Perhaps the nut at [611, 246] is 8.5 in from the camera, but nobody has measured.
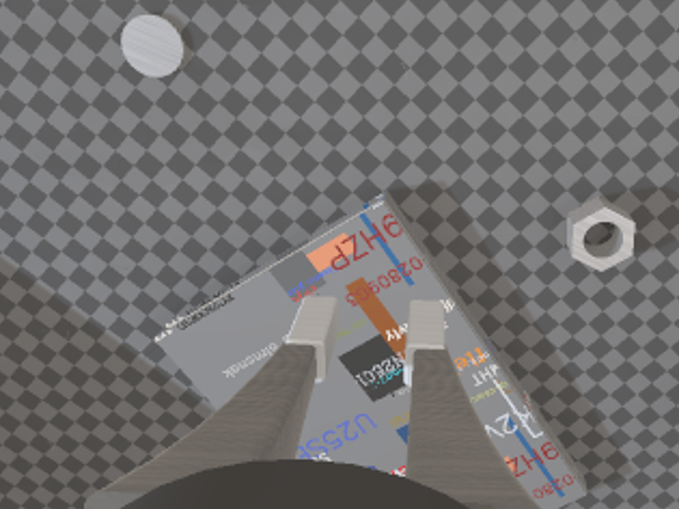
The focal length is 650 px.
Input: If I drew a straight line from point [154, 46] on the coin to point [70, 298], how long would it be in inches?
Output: 5 in
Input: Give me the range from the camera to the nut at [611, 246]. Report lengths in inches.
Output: 10.5 in
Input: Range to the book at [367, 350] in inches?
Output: 11.7 in
